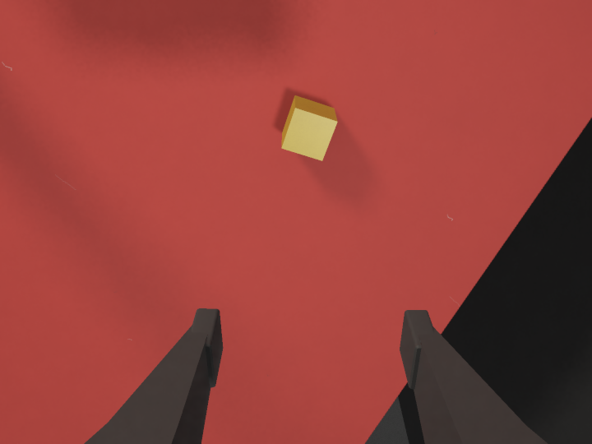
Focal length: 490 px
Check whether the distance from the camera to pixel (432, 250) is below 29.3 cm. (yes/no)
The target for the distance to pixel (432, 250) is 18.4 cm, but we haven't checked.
no
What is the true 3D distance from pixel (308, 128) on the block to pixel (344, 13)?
about 7 cm
